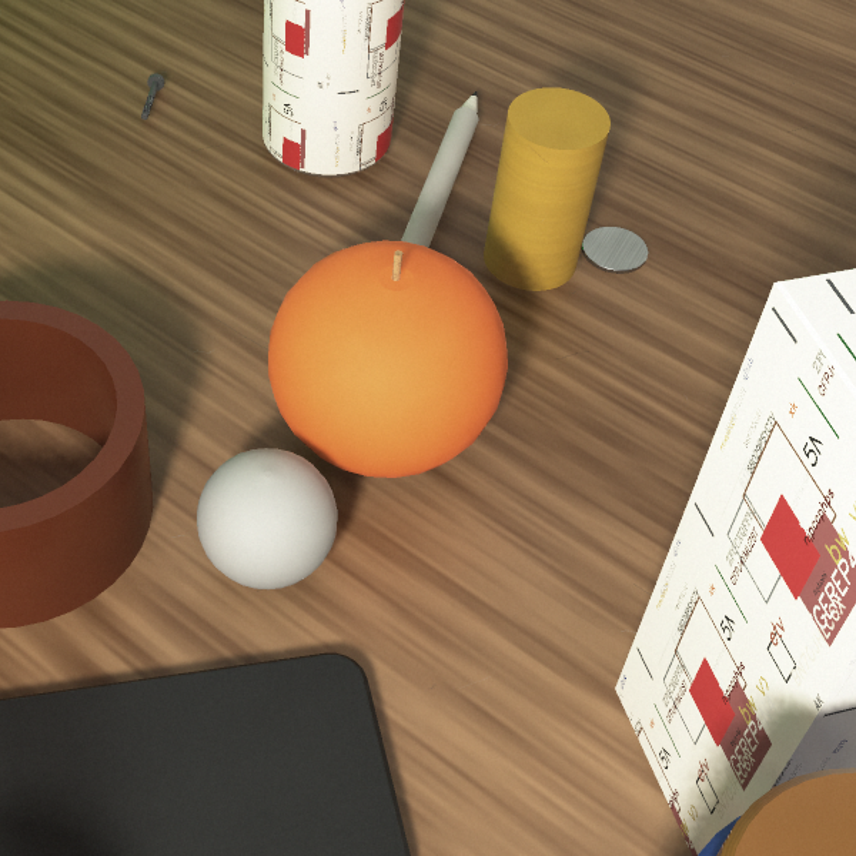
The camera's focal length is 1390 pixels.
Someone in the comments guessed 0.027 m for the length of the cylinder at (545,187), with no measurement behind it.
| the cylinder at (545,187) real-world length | 0.073 m. |
